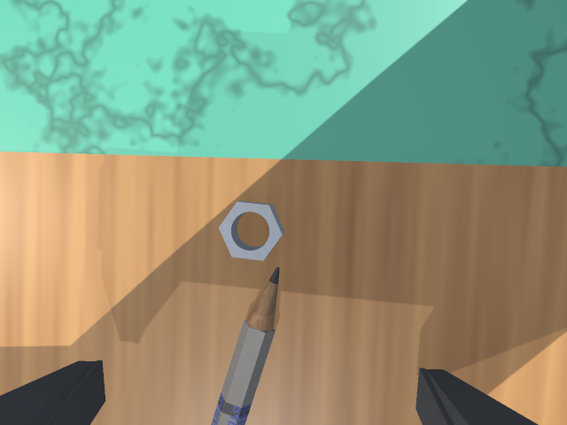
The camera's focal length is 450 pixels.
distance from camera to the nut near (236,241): 0.105m
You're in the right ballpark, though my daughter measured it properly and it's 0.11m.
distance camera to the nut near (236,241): 0.11m
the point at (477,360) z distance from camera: 0.111m
